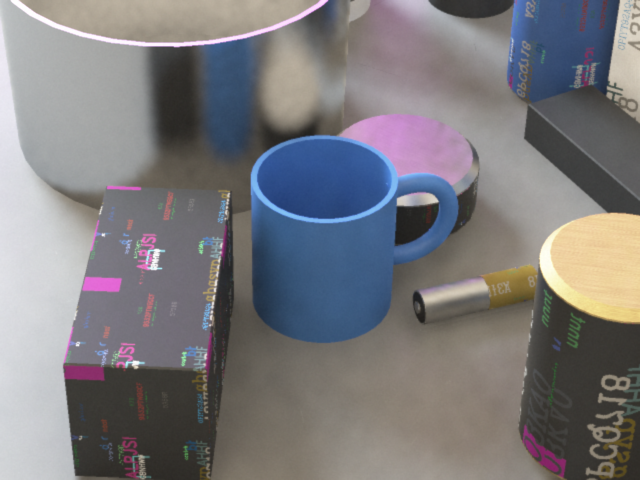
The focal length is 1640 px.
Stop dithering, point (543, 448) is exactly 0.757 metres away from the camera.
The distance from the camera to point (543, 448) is 0.757 metres.
